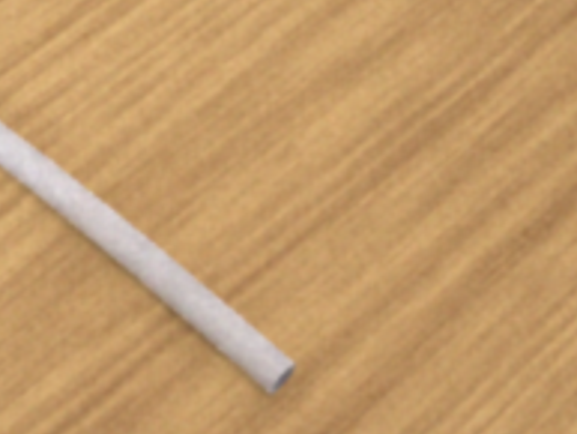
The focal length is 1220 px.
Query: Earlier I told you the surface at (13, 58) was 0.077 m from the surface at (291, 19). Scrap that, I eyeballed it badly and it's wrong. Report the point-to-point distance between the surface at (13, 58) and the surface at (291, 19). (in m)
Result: Around 0.057 m.
